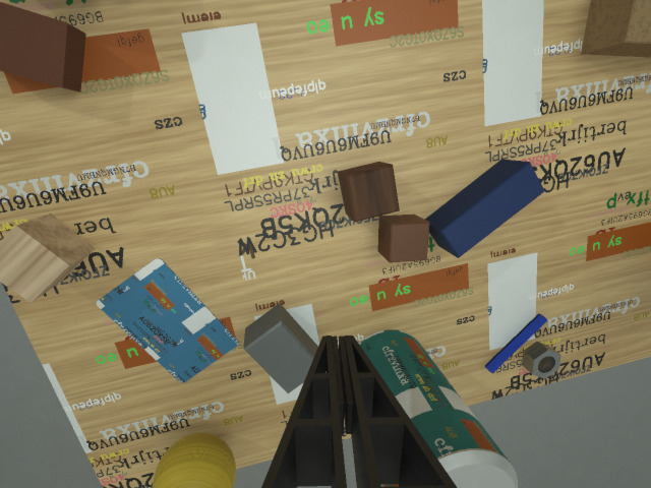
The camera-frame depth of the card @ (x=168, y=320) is 24.9 centimeters.
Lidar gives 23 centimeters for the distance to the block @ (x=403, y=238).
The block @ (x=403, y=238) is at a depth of 23 centimeters.
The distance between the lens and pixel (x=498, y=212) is 23.2 centimeters.
